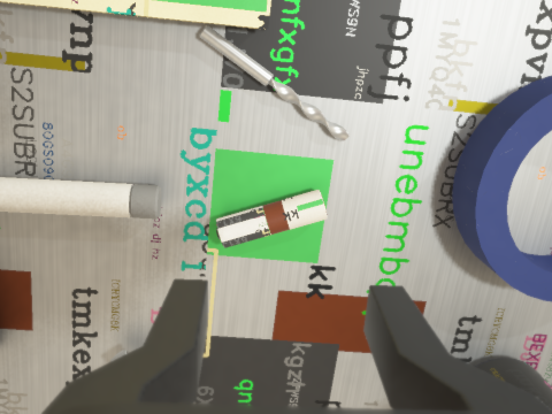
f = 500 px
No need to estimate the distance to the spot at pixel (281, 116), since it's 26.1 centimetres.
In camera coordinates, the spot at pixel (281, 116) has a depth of 26.1 centimetres.
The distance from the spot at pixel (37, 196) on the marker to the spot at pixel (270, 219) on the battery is 11.9 centimetres.
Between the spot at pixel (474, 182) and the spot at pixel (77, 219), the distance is 21.1 centimetres.
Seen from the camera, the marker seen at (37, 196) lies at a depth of 24.5 centimetres.
